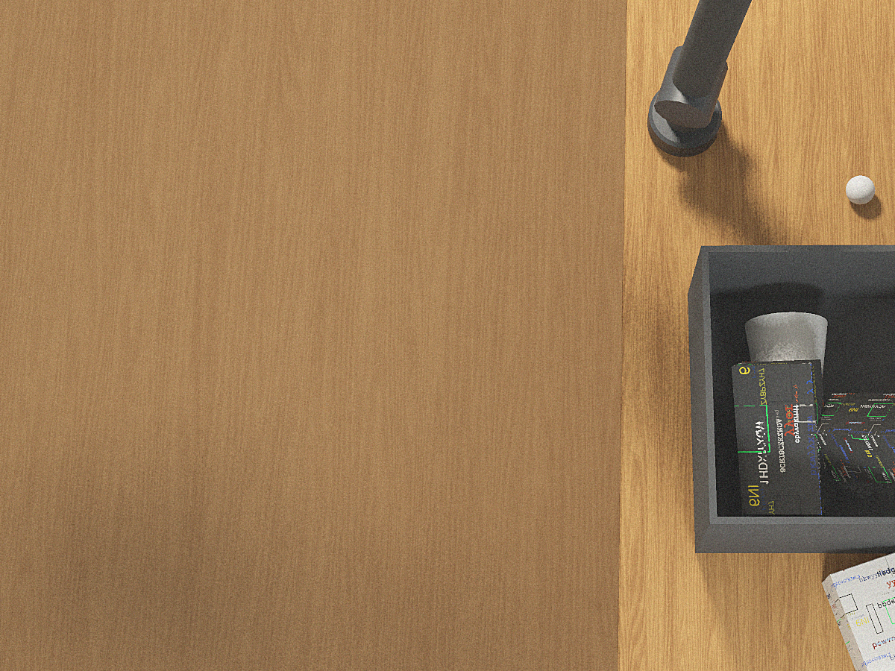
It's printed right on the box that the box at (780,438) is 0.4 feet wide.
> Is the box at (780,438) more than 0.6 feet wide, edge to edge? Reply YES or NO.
NO
